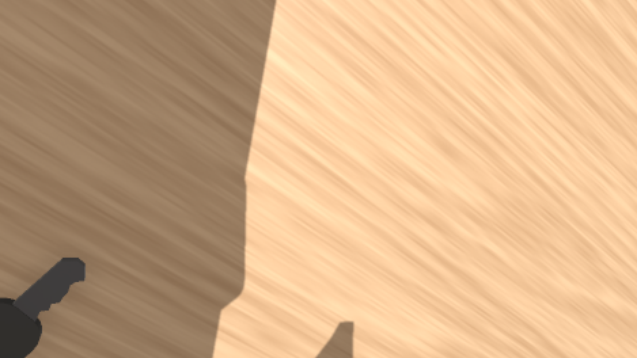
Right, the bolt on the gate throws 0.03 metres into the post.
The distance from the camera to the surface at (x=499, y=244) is 0.2 metres.
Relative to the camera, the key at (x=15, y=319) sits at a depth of 0.14 metres.
